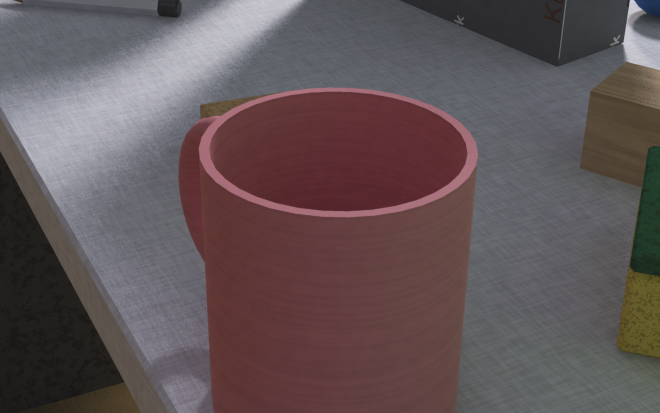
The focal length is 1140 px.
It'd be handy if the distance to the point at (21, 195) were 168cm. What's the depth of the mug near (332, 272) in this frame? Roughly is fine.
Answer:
About 30cm.
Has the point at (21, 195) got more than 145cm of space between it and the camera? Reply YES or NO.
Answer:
NO.
